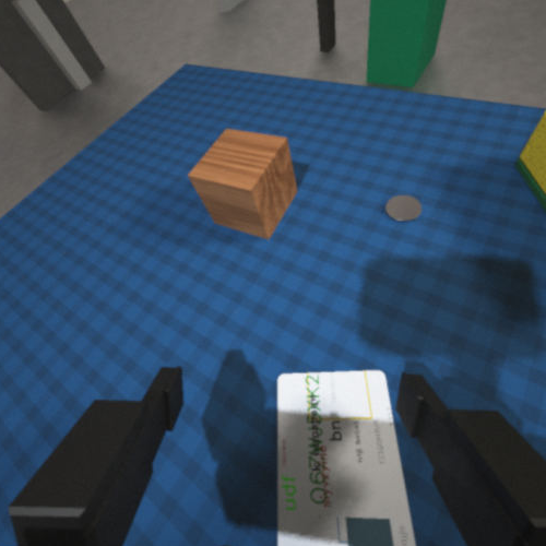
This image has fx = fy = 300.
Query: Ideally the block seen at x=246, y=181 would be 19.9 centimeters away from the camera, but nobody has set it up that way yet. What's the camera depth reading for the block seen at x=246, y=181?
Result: 17.5 centimeters.
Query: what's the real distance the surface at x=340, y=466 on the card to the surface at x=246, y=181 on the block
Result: 15 centimeters.
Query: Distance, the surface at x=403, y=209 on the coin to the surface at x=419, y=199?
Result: 1.5 centimeters.
